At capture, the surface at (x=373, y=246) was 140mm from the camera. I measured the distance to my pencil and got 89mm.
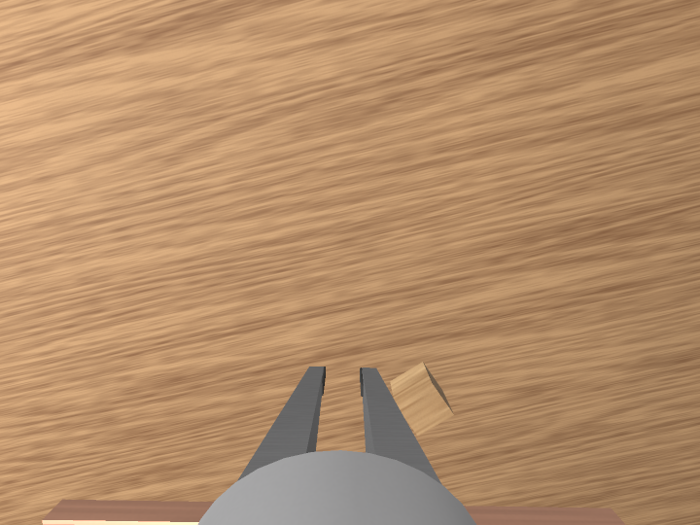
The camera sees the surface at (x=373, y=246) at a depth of 140mm.
